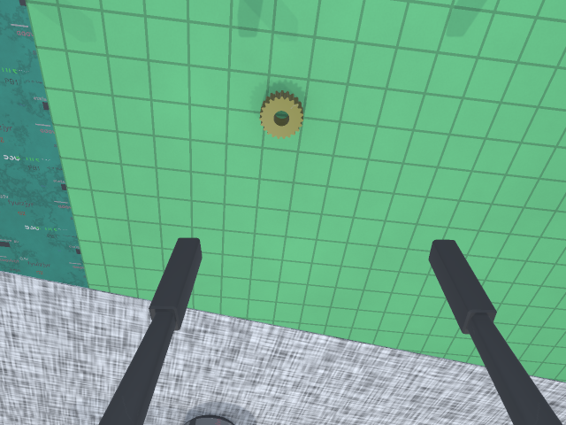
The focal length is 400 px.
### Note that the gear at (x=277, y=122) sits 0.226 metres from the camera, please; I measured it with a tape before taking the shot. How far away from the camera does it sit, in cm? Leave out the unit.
22.6

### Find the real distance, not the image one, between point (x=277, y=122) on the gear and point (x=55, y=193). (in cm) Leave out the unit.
117.3

